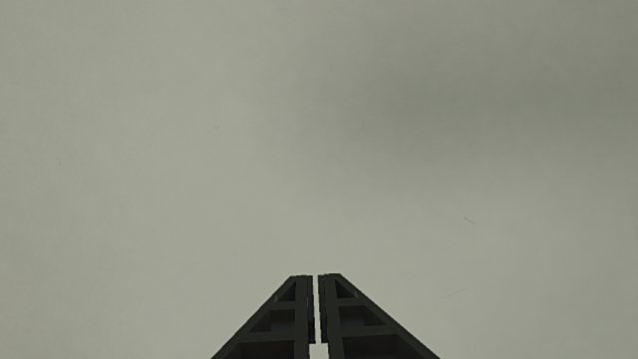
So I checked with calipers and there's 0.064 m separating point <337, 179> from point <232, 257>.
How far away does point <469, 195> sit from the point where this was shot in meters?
0.198
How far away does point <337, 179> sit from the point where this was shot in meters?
0.195
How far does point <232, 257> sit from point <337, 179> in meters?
0.064
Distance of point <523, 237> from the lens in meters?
0.207
